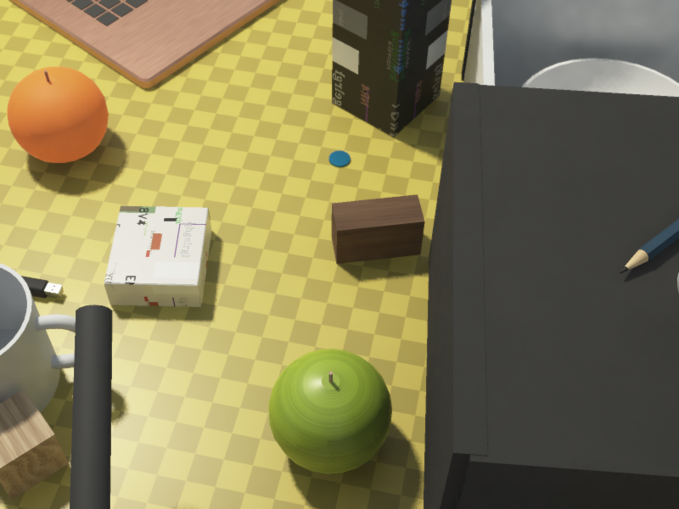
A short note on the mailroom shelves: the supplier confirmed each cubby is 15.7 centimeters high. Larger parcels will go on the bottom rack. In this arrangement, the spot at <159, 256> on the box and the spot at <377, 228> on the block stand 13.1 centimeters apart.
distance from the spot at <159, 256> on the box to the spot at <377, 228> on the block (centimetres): 13.1
